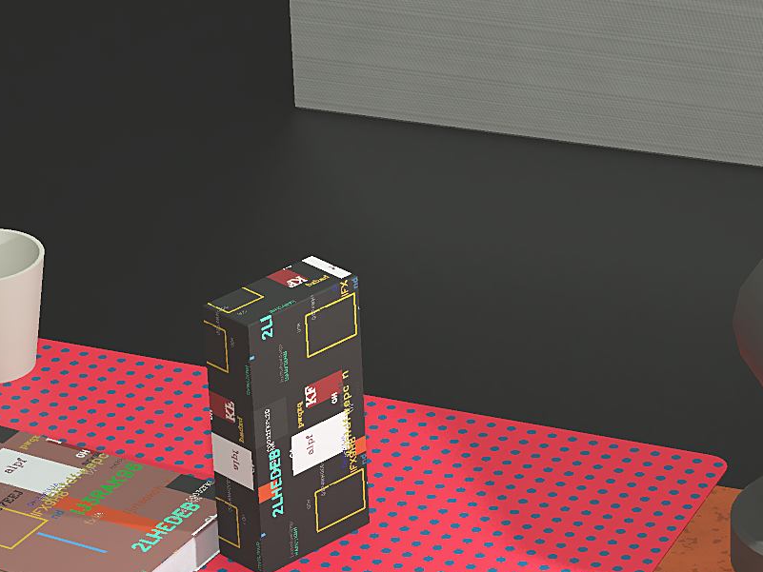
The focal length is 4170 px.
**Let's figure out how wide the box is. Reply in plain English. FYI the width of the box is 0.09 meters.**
No need to estimate: it's 0.09 meters.

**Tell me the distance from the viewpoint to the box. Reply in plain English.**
Depth: 2.3 meters.

